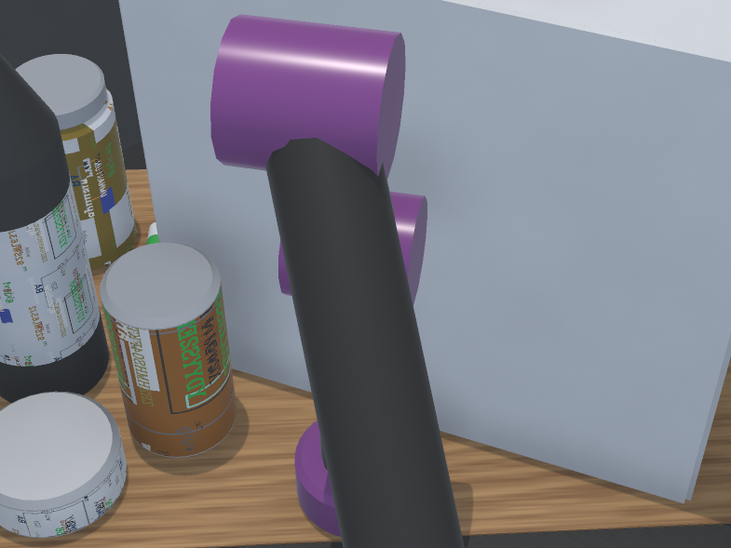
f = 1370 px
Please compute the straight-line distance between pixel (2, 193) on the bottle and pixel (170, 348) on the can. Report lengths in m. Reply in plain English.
The 3D distance between pixel (2, 193) on the bottle and pixel (170, 348) on the can comes to 0.121 meters.
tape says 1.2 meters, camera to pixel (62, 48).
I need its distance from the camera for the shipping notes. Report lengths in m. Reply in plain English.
The range from the camera to pixel (62, 48) is 1.2 meters.
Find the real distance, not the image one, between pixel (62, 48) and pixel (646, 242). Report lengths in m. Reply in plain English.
The 3D distance between pixel (62, 48) and pixel (646, 242) comes to 0.699 meters.
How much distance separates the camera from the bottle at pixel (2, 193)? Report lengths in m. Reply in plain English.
The bottle at pixel (2, 193) has a depth from the camera of 0.711 meters.
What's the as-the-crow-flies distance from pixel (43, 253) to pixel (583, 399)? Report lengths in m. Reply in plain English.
Measured in 3D, the distance from pixel (43, 253) to pixel (583, 399) is 0.308 meters.
